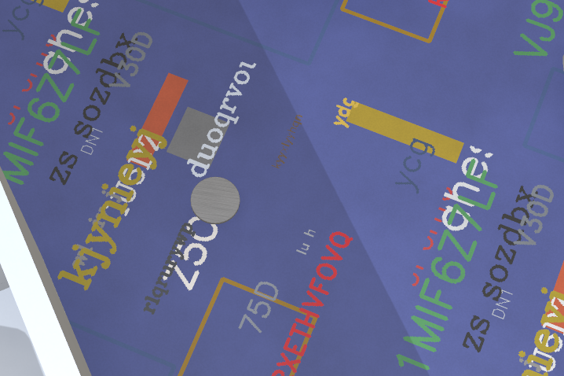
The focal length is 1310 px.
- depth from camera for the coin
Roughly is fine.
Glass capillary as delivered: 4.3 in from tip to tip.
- 25 in.
